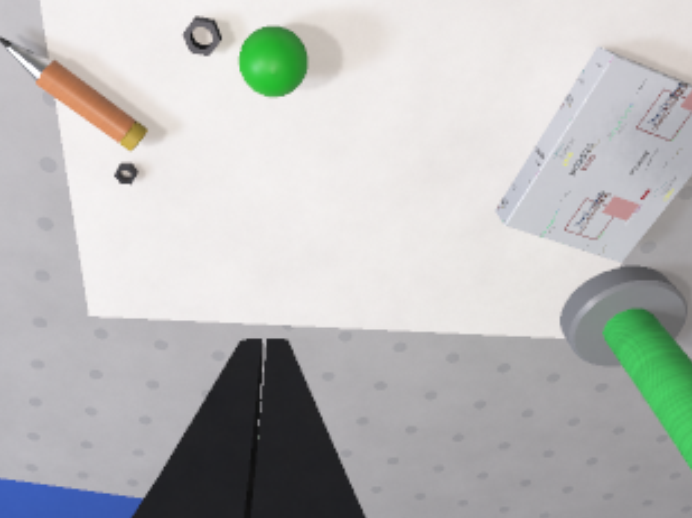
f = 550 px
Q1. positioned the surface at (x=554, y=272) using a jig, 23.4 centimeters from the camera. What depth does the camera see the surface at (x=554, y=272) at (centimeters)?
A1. 23.4 centimeters.

